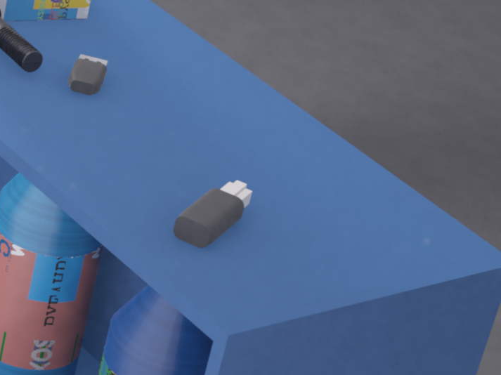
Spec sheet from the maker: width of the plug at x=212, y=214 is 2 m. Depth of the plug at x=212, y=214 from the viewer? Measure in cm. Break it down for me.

2 m can't be right, so I'll go by the picture.
Physical size ≈ 1.9 cm
Opposite edges: (200, 197), (227, 229)
Size in pixels = sqrt((227 - 200)^2 + (229 - 197)^2) = 42 px
Focal length ≈ 2030 px
Distance = focal length * physical size / size in pixels = 2030 * 1.9 / 42 = 91.8 cm
